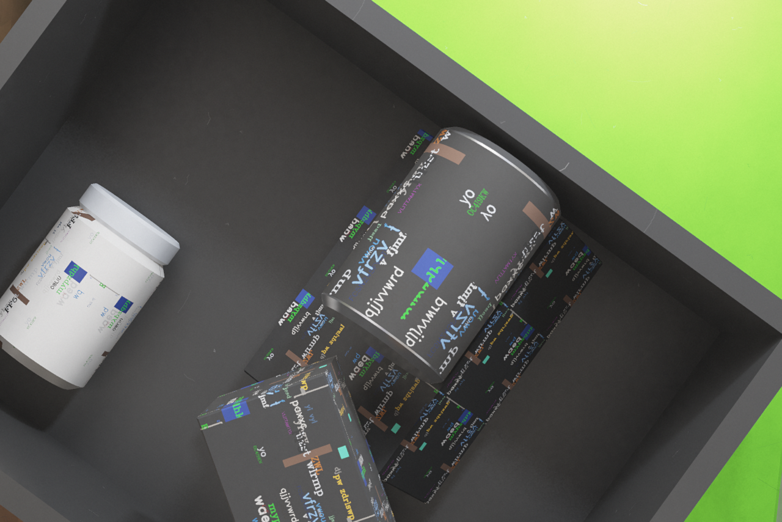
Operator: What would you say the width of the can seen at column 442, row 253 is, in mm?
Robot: 73 mm
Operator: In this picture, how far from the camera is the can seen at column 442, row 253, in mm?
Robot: 868 mm
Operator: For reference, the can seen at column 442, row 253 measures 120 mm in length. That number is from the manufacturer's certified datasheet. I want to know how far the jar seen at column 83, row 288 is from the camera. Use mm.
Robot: 1000 mm
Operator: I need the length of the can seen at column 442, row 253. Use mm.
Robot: 120 mm
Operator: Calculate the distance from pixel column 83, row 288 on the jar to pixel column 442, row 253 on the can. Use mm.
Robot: 223 mm
